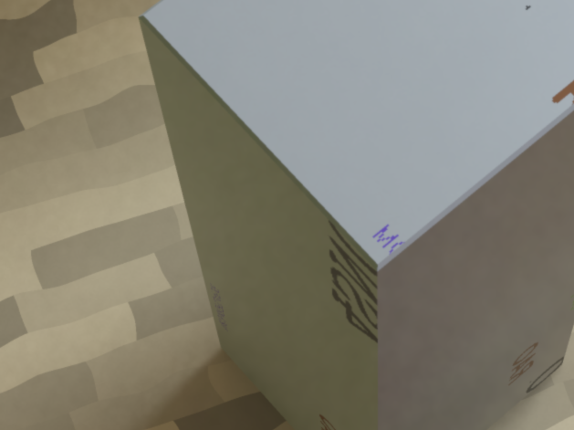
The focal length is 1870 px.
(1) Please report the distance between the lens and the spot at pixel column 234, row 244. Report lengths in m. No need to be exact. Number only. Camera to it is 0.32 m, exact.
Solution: 0.32
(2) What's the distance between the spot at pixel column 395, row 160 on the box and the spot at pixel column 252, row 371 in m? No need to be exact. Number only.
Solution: 0.14
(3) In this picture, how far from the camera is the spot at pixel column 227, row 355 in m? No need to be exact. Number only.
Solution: 0.41
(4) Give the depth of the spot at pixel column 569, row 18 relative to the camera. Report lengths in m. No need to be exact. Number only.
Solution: 0.27
